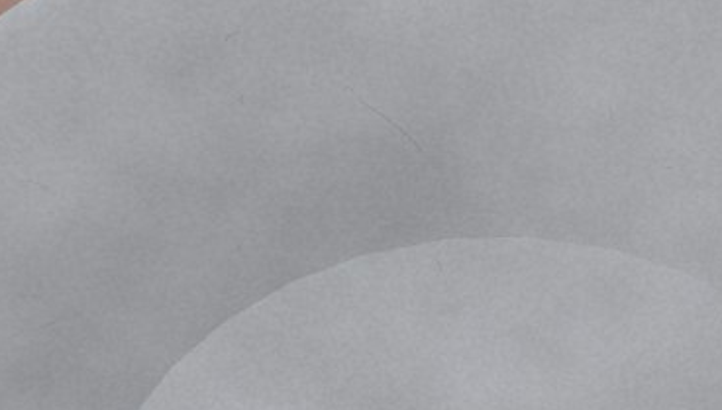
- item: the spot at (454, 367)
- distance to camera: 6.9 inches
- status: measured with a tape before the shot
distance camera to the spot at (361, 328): 6.9 inches
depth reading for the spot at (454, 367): 6.9 inches
